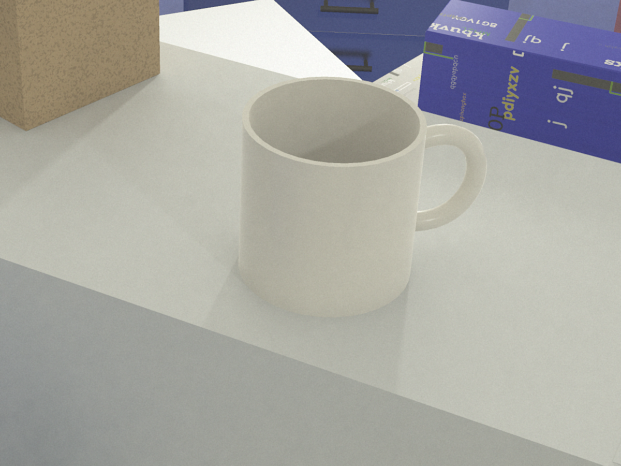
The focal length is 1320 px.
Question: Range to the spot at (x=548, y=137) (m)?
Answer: 0.823 metres

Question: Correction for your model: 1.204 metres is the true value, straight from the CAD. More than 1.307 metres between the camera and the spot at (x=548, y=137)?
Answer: nope

